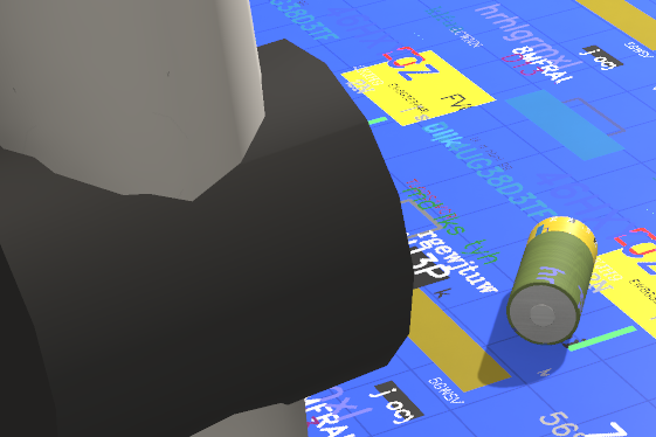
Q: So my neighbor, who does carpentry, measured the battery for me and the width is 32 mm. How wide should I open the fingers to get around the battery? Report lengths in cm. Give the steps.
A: Real span ≈ 3.2 cm, as given
There's nothing to calculate: the width is 3.2 cm.
